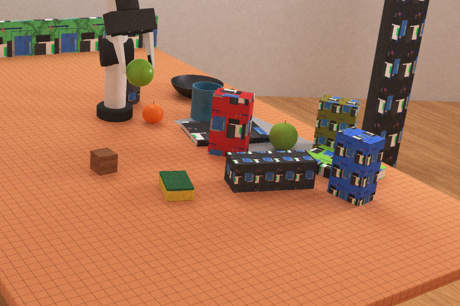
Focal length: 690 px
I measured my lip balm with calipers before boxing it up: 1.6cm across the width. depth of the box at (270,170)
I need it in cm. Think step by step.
True size ~ 9.9 cm
Edges: (270, 151), (271, 190)
Apparent size = sqrt((271 - 270)**2 + (190 - 151)**2) = 39 px
Depth = focal length * true size / apparent size = 690 * 9.9 / 39 = 175.2 cm
